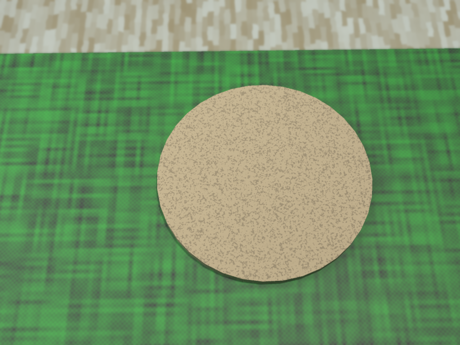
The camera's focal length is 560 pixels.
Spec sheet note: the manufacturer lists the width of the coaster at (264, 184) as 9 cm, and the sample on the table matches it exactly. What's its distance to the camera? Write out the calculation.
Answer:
True size = 9.0 cm (your figure)
Edges: (157, 184), (372, 184)
Apparent size = 372 − 157 = 215 px
Depth = focal length × true size / apparent size = 560 × 9.0 / 215 = 23.4 cm
